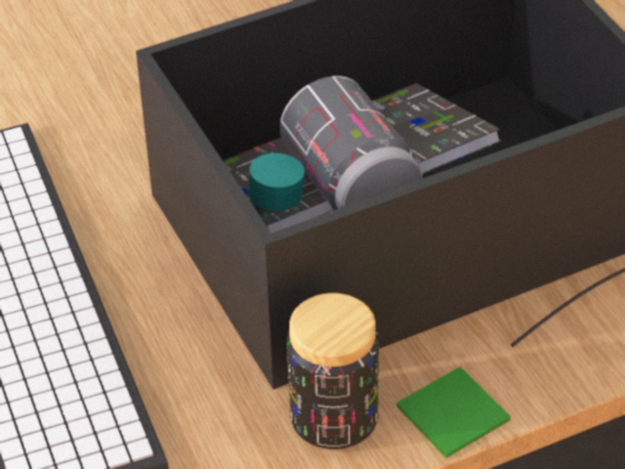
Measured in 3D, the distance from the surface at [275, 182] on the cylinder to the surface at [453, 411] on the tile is 0.8 feet.
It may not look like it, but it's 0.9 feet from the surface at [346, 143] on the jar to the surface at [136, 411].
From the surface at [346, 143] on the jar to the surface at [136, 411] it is 0.9 feet.
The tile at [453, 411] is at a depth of 5 feet.
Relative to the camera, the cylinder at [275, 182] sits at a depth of 5 feet.
